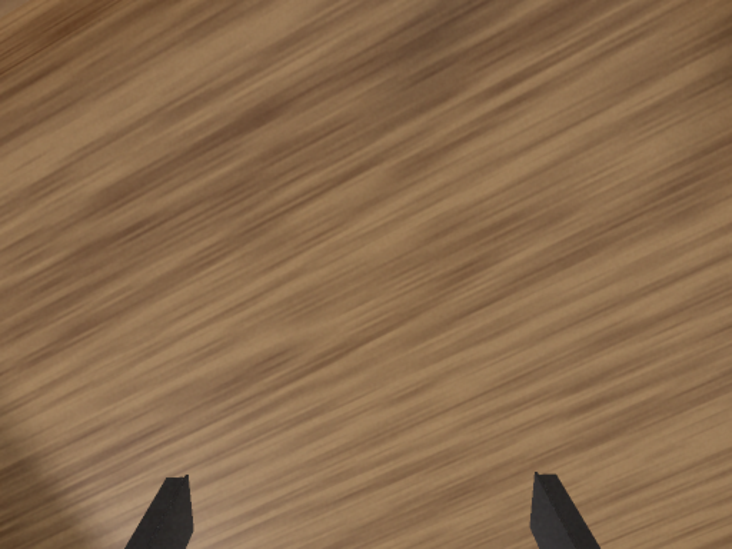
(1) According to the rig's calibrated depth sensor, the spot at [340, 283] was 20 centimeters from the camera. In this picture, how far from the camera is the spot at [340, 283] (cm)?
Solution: 20 centimeters
